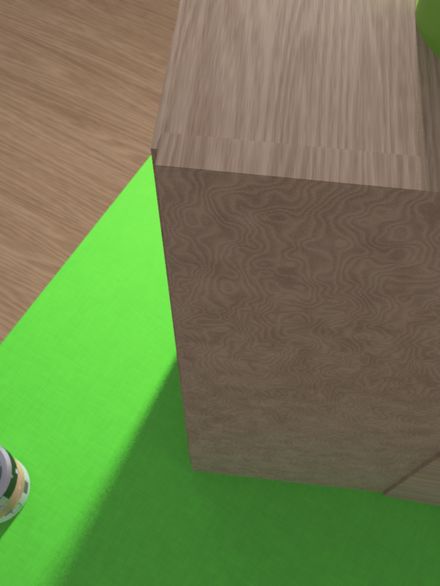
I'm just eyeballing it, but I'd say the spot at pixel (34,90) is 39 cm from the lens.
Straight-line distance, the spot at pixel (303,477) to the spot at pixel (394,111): 60 cm.
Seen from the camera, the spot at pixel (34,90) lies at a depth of 201 cm.
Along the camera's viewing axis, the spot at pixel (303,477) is 79 cm out.
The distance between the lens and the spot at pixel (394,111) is 28 cm.
